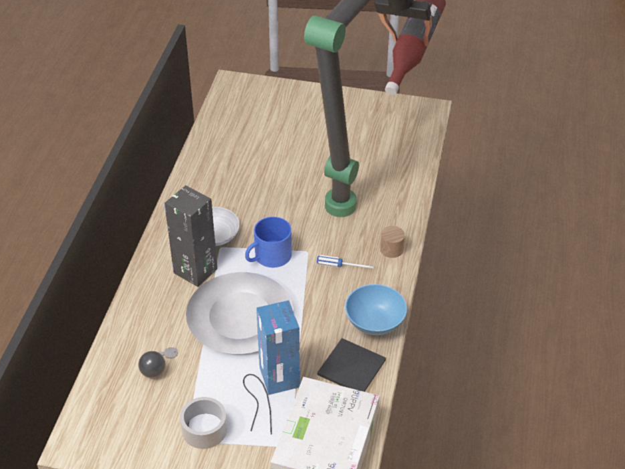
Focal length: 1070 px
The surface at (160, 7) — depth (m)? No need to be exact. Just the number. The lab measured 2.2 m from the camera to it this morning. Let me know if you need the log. 2.2
